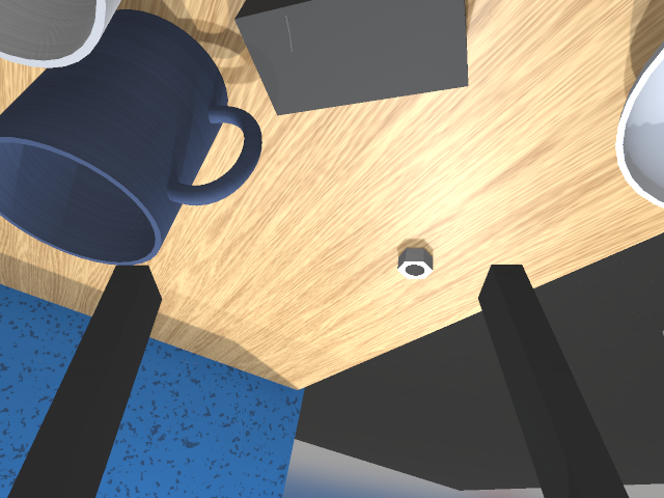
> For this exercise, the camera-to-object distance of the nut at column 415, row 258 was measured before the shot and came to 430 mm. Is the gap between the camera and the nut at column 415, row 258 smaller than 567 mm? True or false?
True.
